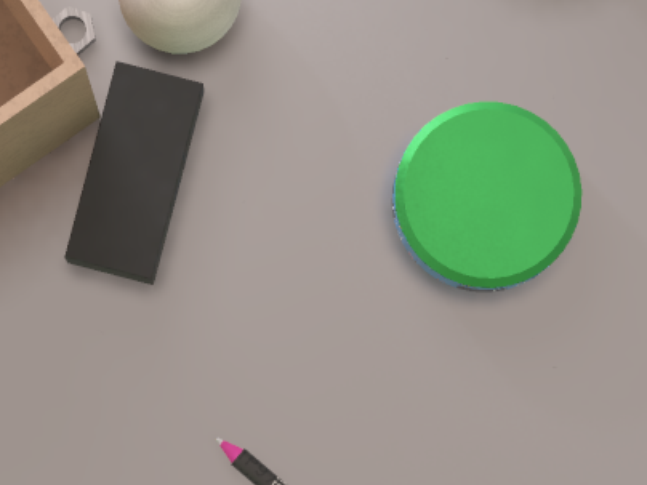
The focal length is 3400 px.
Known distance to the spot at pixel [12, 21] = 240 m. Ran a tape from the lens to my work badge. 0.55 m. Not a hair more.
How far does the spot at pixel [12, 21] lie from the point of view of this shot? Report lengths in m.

It looks closer to 1.58 m, so I'd double-check that 240 m.

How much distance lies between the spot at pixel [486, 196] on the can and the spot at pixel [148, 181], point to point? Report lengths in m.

0.15 m.

